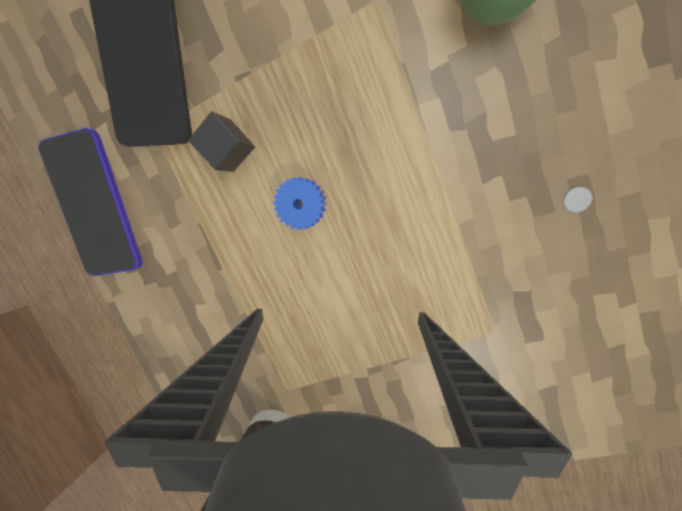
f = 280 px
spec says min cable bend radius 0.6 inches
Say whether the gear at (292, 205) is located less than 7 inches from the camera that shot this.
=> No
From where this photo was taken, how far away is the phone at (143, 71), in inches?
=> 9.6 inches
